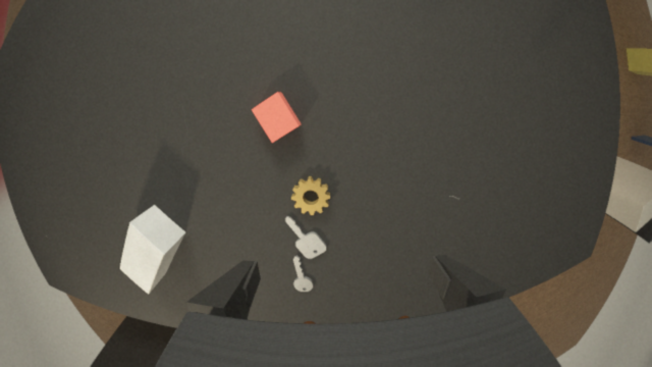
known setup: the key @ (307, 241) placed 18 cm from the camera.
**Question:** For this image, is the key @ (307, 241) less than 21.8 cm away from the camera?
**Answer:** Yep.

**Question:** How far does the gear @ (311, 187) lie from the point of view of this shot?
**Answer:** ~16.2 cm.

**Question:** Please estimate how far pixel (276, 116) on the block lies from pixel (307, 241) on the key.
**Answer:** ~9.4 cm.

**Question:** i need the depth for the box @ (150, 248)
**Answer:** ~15.1 cm.

